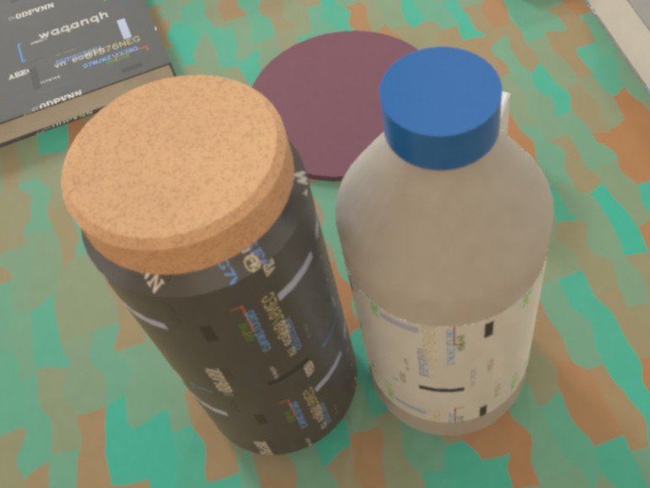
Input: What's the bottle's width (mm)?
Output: Approx. 61 mm.
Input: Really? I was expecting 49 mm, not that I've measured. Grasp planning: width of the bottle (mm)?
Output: Approx. 61 mm.
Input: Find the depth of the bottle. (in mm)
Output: Approx. 198 mm.
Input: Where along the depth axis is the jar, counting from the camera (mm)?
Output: Approx. 180 mm.
